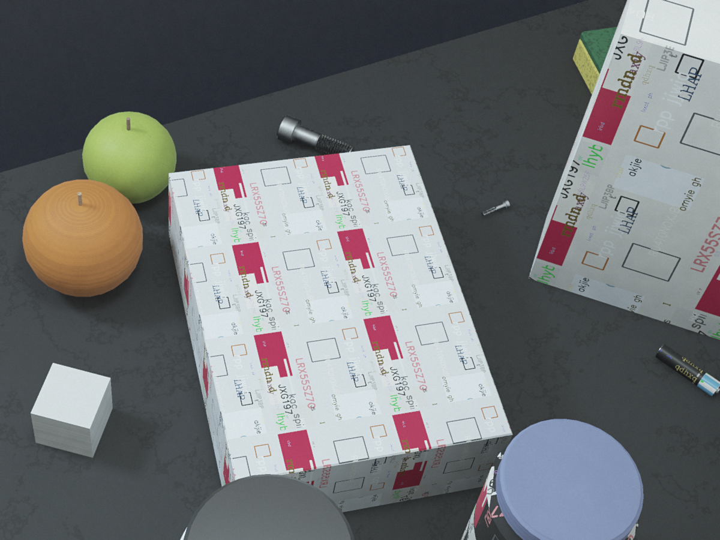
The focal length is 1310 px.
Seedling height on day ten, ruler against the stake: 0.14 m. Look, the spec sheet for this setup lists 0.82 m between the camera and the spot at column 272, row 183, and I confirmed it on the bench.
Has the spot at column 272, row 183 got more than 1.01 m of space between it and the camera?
no
